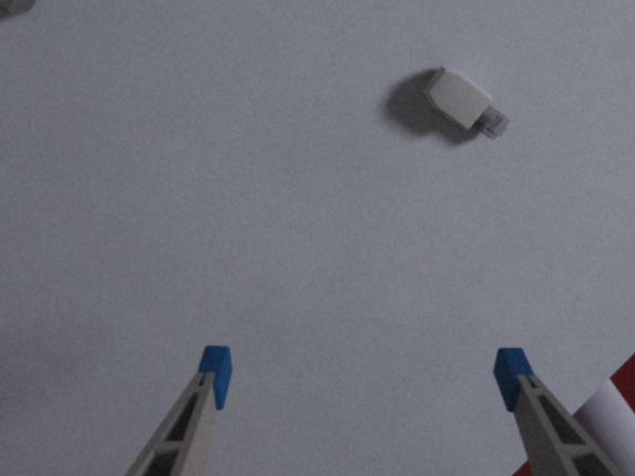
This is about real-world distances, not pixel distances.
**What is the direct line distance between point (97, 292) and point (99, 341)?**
3.5 cm

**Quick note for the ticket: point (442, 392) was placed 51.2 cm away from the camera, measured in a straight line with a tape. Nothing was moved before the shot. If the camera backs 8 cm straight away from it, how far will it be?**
59.2 cm

